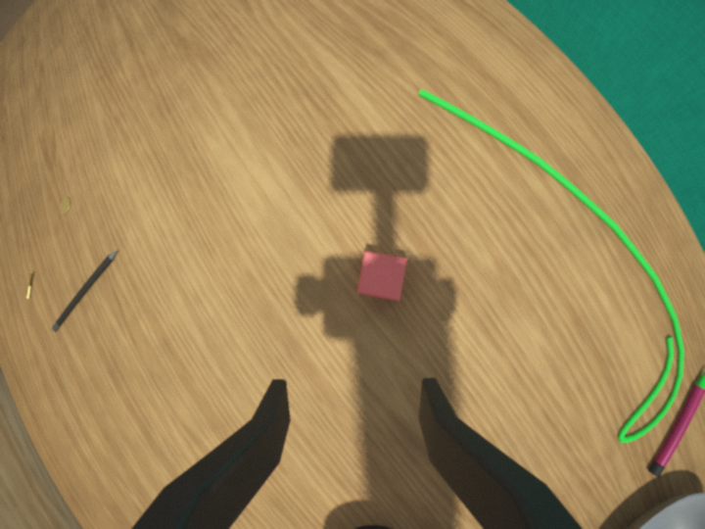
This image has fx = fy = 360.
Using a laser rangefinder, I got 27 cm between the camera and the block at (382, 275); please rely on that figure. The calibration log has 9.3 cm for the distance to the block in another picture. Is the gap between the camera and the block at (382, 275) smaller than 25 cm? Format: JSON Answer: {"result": false}
